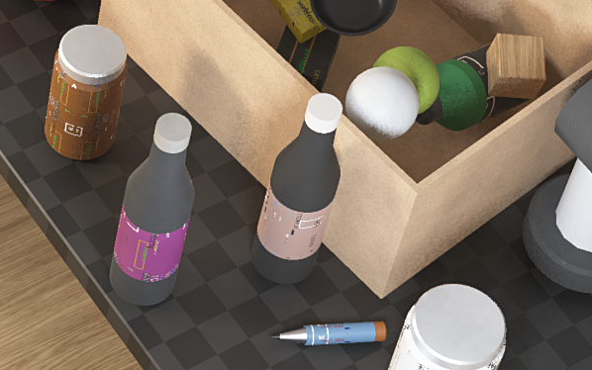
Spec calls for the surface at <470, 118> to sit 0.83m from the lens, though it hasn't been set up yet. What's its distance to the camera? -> Around 2.53m.
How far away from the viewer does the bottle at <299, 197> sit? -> Around 2.36m.
